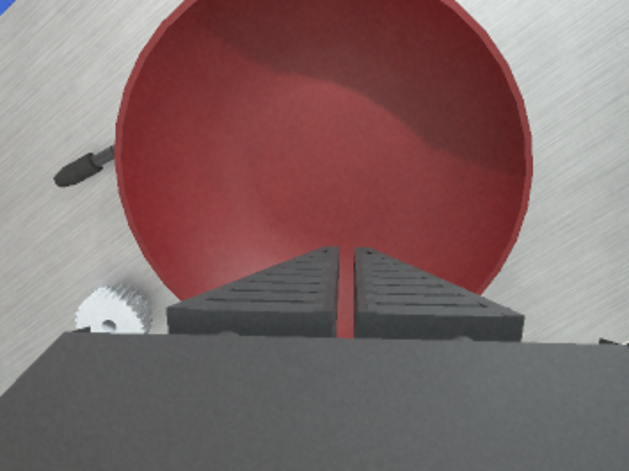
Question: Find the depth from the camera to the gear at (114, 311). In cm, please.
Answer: 29.9 centimeters

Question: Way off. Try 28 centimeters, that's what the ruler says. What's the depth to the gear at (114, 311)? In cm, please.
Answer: 28 centimeters

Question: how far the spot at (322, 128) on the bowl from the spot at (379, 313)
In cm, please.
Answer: 17.8 centimeters

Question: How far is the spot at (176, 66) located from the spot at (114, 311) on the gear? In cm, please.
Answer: 13.2 centimeters

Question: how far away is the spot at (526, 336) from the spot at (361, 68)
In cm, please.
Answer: 16.3 centimeters

